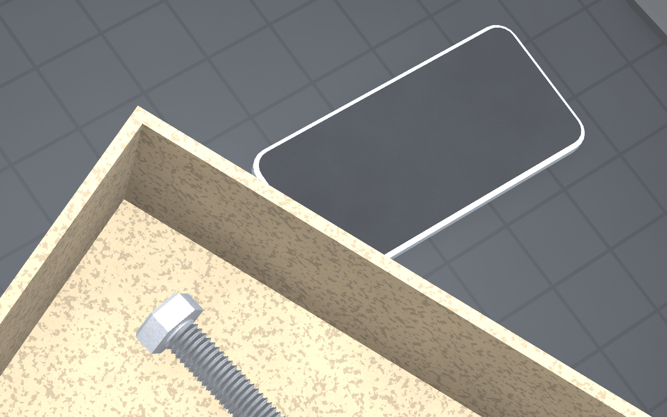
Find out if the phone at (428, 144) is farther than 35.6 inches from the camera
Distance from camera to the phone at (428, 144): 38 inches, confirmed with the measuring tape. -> yes
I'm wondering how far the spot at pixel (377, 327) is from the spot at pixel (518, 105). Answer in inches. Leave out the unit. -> 5.9
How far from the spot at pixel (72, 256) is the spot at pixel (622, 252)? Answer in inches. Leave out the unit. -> 10.7
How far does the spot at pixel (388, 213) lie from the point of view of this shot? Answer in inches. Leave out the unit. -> 37.2
